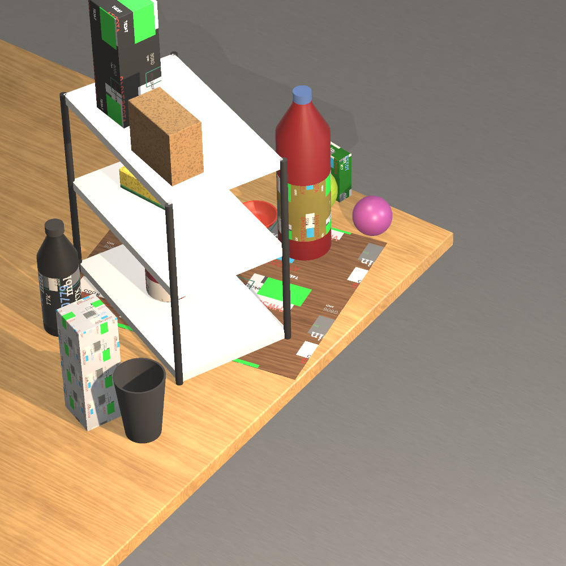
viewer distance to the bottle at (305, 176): 4.14 m
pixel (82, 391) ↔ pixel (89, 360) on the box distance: 0.06 m
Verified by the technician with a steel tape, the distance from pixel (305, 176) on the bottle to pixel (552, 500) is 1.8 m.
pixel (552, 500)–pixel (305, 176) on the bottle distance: 1.8 m
